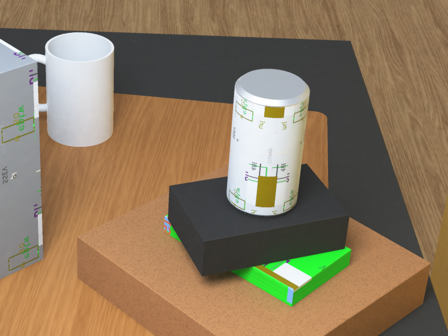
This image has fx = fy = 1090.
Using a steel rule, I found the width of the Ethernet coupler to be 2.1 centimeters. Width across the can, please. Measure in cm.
around 6.5 centimeters

